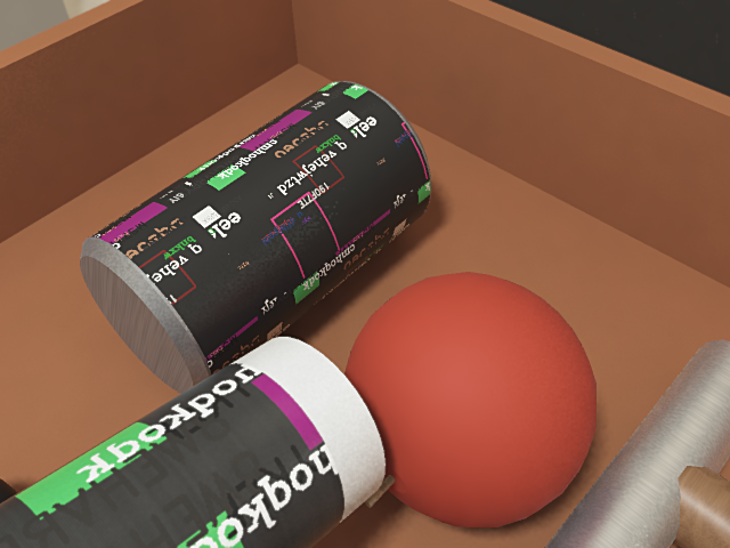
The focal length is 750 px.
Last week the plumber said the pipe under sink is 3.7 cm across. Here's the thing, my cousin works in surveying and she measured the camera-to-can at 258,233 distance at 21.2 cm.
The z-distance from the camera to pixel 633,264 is 27 cm.
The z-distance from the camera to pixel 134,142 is 30.9 cm.
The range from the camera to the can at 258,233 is 21.2 cm.
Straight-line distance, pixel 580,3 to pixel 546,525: 37.5 cm.
